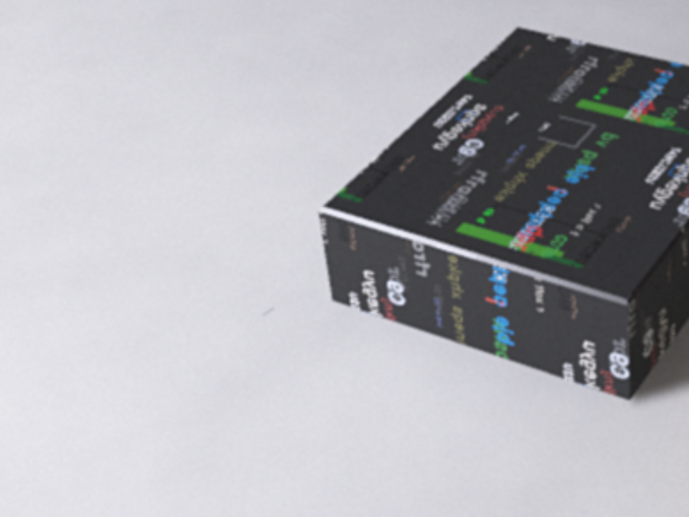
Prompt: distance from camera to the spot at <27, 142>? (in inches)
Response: 17.3 in, roughly.

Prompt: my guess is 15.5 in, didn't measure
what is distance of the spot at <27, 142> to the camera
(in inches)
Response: Looks like 17.3 in.

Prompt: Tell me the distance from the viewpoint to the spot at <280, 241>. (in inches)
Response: 15.3 in or so.

